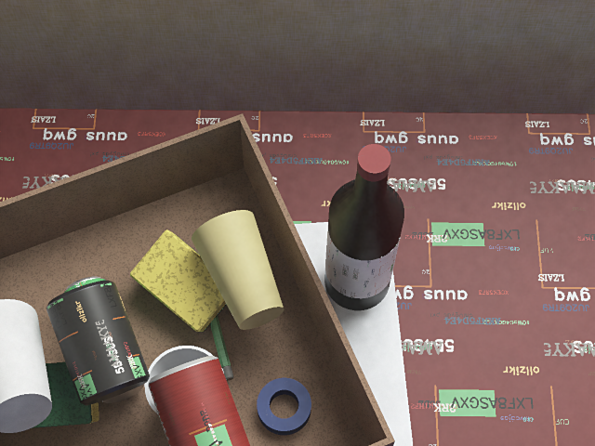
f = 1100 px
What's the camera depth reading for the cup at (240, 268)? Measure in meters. 1.151
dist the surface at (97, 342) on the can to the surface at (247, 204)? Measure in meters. 0.3
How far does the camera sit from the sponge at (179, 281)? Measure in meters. 1.211
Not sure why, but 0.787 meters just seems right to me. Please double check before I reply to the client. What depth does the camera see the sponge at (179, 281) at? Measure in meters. 1.211
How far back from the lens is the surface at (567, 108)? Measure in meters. 1.61
